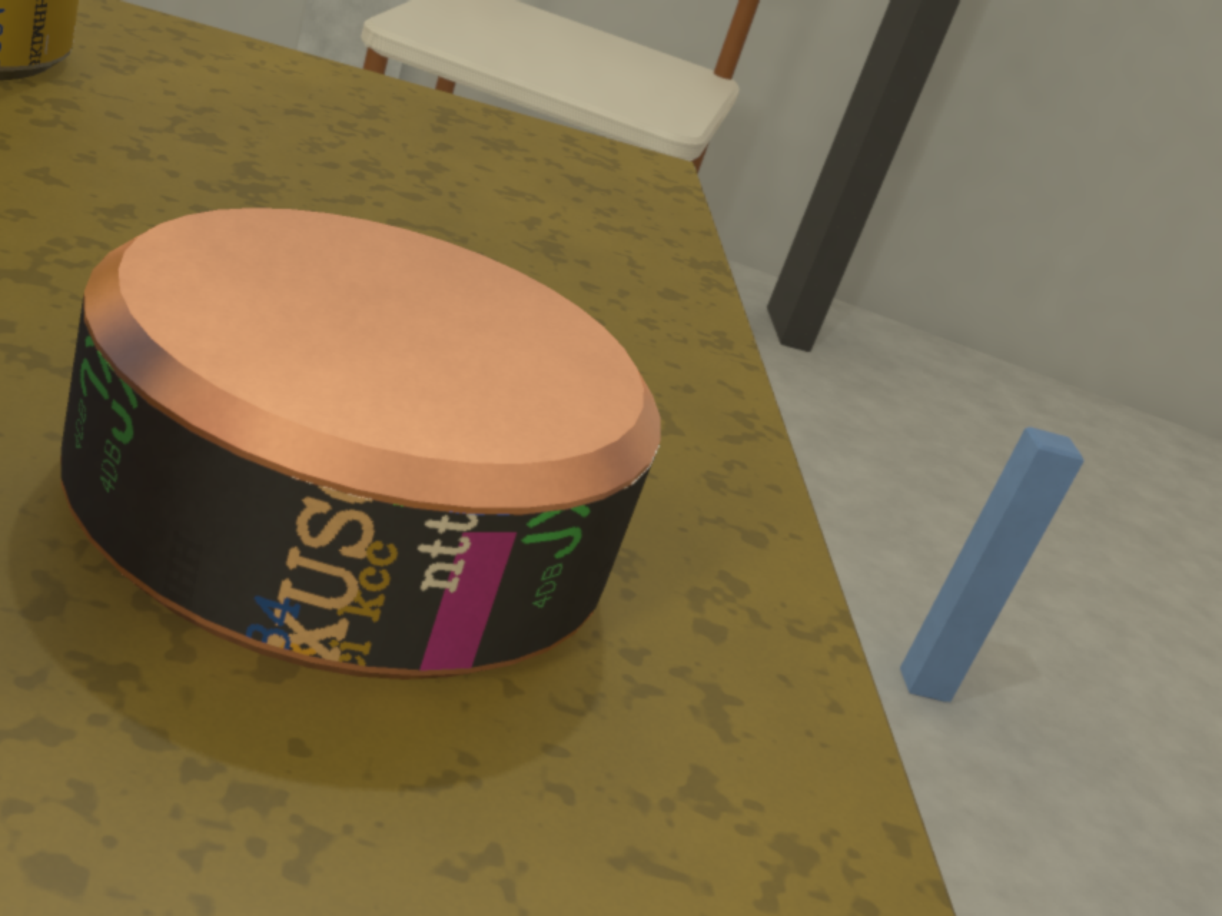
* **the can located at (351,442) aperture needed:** 3.1 inches
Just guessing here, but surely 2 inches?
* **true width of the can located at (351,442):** 3.1 inches
